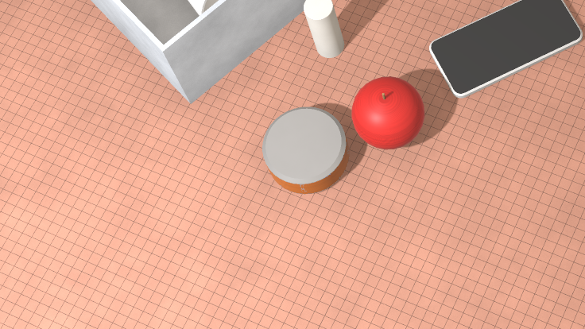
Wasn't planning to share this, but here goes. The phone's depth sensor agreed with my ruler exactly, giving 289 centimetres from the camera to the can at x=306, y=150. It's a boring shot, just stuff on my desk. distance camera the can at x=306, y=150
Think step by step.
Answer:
Distance from the camera = 289.0 cm (your figure)
Answer: 289.0 cm
